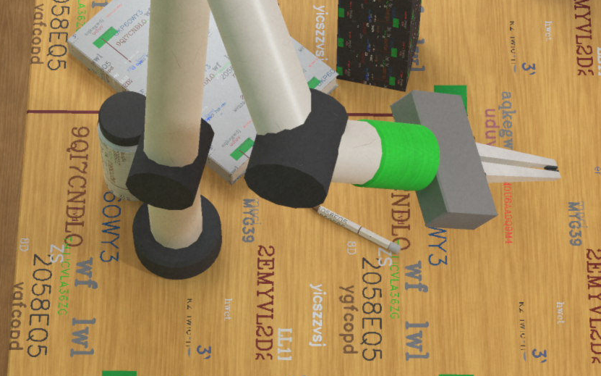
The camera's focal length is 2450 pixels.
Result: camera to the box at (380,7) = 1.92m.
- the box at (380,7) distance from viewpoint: 1.92m.
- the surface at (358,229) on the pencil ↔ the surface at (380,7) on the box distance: 0.18m.
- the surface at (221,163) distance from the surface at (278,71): 0.46m.
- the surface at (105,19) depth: 2.03m.
